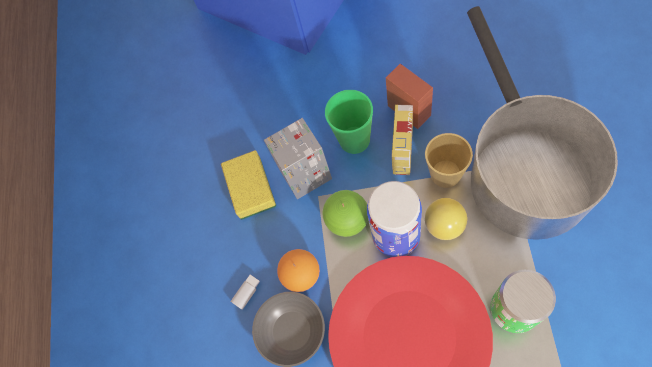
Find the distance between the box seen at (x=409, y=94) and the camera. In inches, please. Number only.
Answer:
37.5
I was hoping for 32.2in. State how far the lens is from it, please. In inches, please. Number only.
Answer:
37.5
